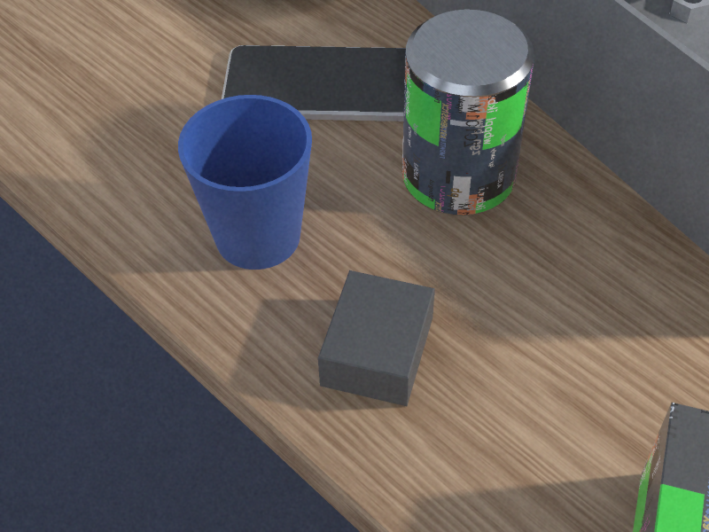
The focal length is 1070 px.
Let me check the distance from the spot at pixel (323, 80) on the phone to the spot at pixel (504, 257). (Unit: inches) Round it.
8 in
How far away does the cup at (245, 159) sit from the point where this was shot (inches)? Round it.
26 in
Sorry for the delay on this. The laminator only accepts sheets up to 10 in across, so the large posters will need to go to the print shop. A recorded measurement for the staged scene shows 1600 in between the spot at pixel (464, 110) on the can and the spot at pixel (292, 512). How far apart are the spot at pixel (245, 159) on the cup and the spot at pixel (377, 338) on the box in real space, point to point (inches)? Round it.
6 in
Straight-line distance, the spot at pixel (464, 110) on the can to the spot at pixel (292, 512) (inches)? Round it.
Roughly 35 in. The 1600 in figure must have the wrong number or unit.
